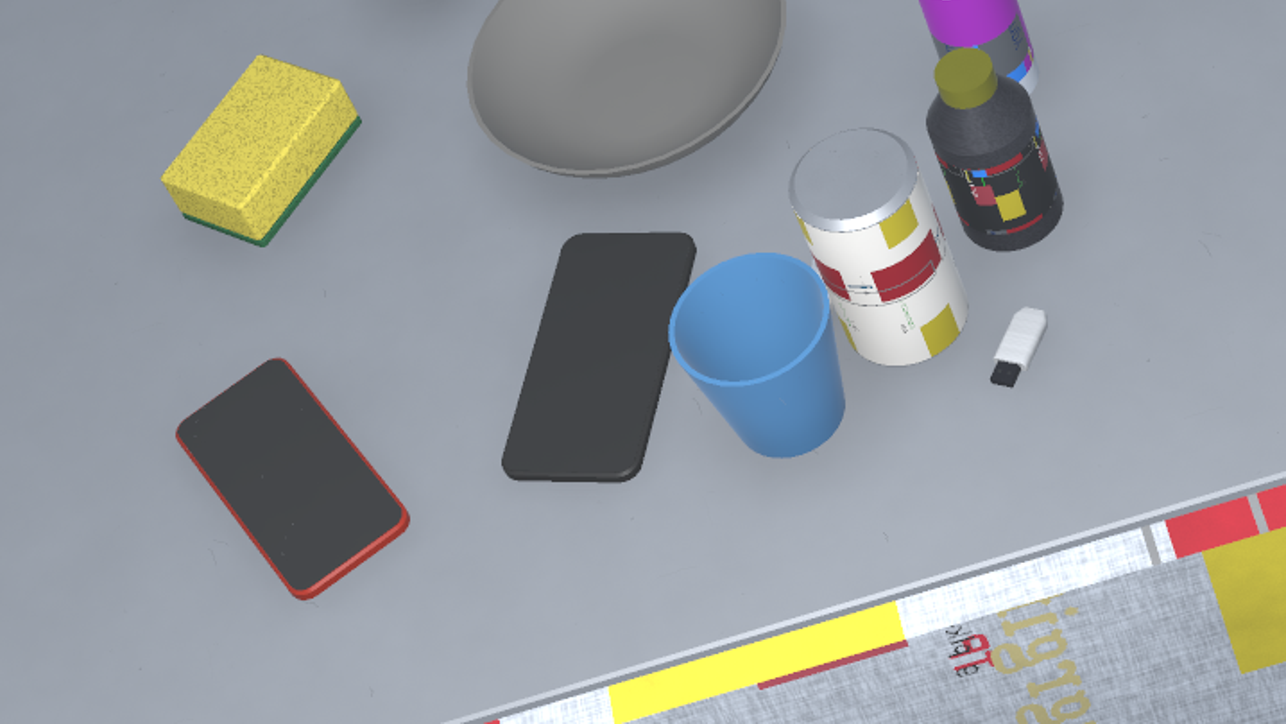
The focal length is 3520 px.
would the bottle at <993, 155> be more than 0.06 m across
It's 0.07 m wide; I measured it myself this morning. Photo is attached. Yes.
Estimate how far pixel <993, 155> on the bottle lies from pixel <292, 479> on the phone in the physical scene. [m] Approximately 0.55 m.
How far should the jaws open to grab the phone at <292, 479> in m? Approximately 0.1 m.
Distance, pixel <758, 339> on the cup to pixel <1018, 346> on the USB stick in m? Approximately 0.18 m.
